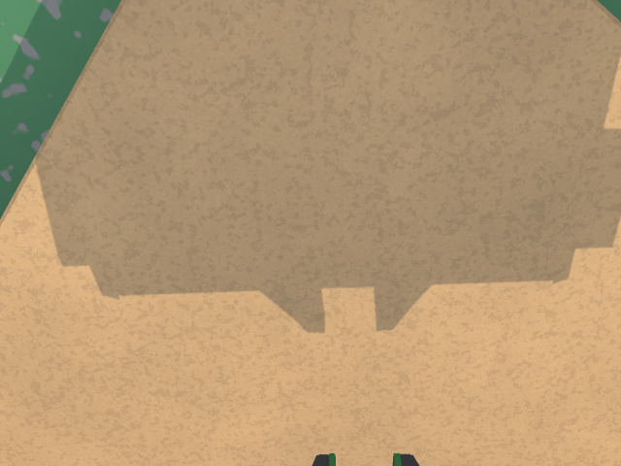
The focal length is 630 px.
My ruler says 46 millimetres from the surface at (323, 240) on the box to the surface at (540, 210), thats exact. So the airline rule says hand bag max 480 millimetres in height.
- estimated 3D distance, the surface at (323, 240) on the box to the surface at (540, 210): 46 millimetres.
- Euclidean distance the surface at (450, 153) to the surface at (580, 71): 28 millimetres.
